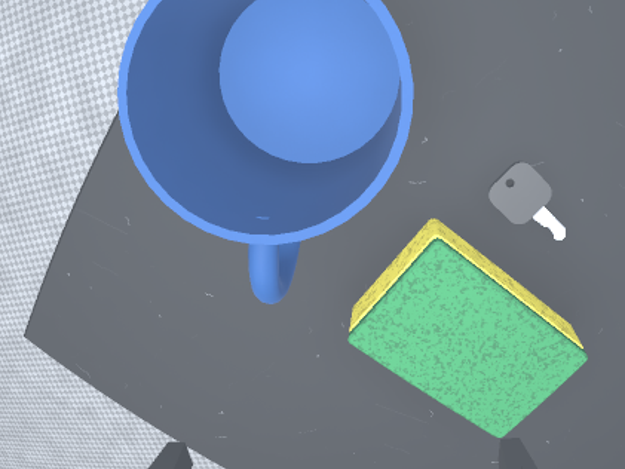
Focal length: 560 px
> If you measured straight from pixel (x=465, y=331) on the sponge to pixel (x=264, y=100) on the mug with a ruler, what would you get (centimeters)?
approximately 13.2 cm
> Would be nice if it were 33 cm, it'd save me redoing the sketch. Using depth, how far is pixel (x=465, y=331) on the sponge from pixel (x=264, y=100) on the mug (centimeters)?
approximately 13.2 cm
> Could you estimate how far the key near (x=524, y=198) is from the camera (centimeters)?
approximately 23.4 cm
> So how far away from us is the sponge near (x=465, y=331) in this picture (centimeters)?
approximately 23 cm
